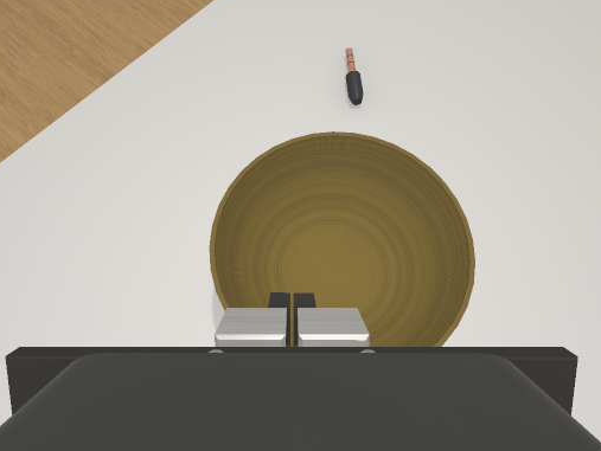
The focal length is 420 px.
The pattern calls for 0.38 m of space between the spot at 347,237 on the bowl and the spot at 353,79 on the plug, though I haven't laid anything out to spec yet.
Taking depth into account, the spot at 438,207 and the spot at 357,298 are 0.084 m apart.
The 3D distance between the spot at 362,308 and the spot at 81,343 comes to 0.197 m.
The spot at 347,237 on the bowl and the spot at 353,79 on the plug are 0.142 m apart.
